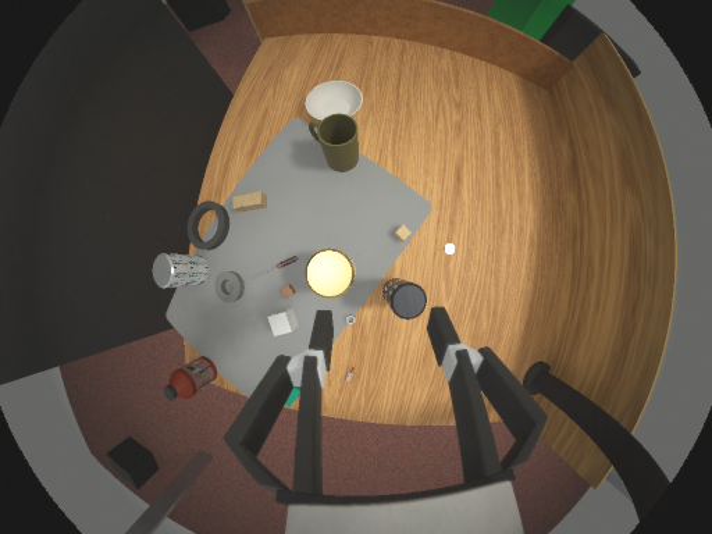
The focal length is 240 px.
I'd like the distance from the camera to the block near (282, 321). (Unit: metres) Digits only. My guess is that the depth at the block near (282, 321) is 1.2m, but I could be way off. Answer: 0.41
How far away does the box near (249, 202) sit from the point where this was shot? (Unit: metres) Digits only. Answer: 0.423
